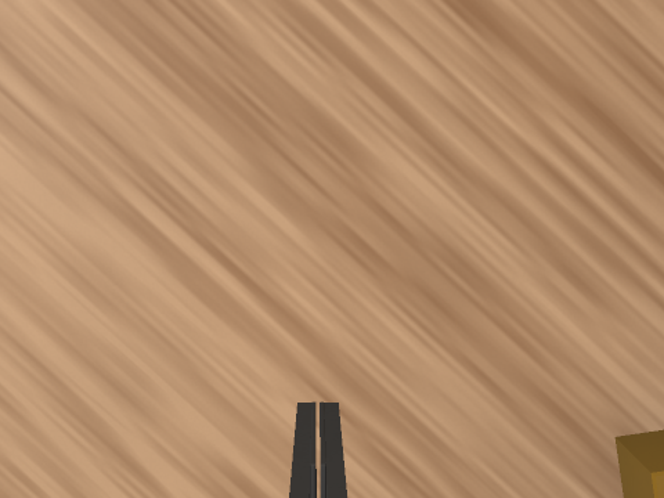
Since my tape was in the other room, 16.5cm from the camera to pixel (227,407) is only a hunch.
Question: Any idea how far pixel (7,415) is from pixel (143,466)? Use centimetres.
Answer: Going straight from pixel (7,415) to pixel (143,466) covers 4.3cm.

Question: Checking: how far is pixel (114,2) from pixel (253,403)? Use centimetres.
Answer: The 3D distance between pixel (114,2) and pixel (253,403) comes to 11.7cm.

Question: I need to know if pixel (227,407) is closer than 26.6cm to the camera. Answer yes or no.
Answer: yes

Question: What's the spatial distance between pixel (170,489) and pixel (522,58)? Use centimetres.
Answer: A straight line from pixel (170,489) to pixel (522,58) would be 15.5cm long.

